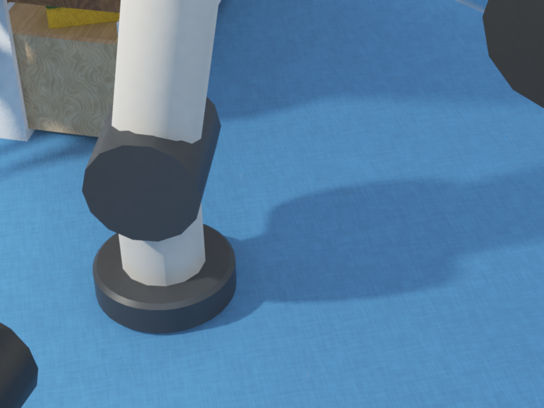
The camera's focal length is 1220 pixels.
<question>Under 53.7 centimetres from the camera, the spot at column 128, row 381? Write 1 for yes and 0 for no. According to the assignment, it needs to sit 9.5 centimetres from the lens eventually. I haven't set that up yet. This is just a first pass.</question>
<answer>0</answer>
